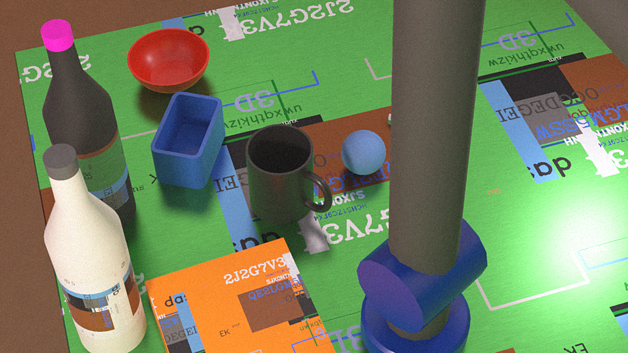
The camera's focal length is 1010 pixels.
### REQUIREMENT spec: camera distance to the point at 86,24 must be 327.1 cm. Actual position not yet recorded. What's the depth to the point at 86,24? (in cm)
About 249.2 cm from the camera.

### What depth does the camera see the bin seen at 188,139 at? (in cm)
About 131.5 cm from the camera.

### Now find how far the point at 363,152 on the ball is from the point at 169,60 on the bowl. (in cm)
Roughly 34 cm in a straight line.

